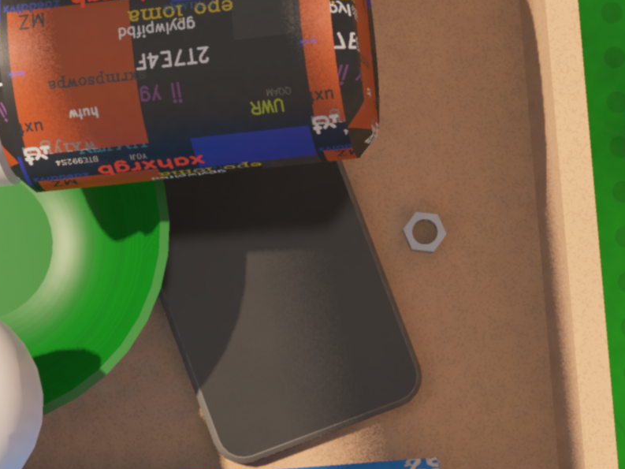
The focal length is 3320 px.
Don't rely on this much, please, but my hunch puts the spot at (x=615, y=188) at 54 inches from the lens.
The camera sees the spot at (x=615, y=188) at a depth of 45 inches.
